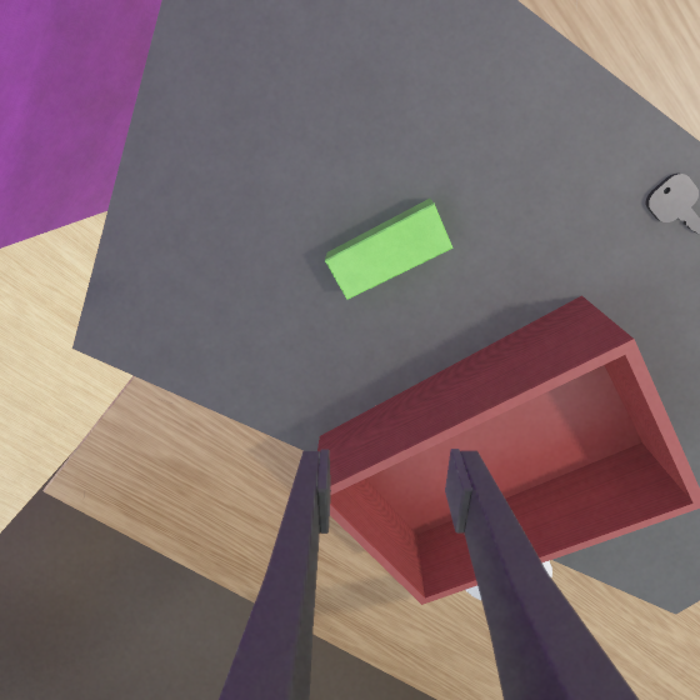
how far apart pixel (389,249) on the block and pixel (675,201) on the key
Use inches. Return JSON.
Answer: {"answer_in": 7}
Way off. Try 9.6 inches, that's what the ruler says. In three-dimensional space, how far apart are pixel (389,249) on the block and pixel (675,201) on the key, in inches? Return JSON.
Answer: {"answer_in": 9.6}
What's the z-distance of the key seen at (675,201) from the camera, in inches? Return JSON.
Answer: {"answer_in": 13.9}
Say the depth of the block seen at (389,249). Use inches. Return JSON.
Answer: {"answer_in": 14.2}
